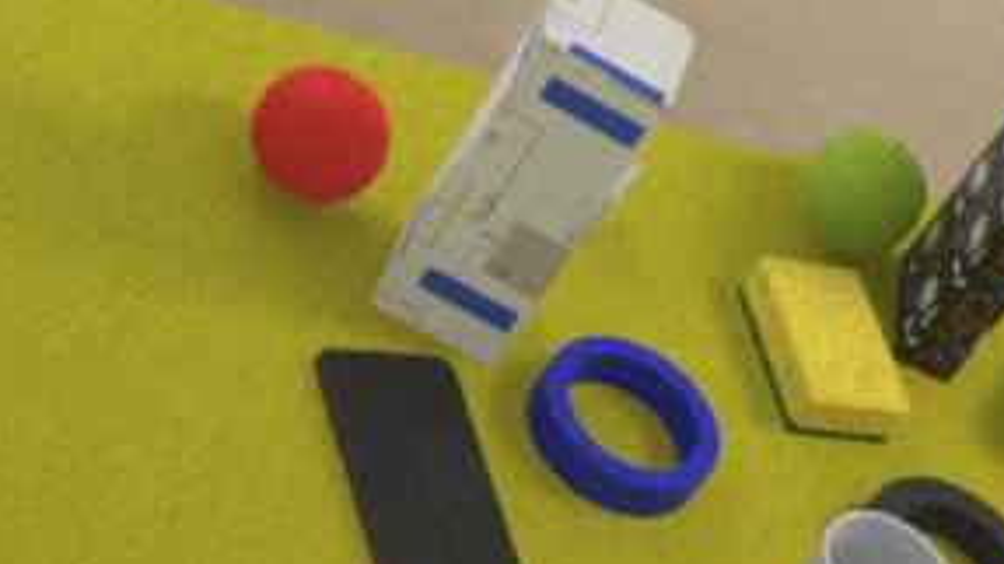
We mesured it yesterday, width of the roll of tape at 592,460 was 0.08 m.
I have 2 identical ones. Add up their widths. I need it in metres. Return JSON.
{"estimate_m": 0.16}

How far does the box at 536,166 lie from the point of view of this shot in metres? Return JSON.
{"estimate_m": 1.14}

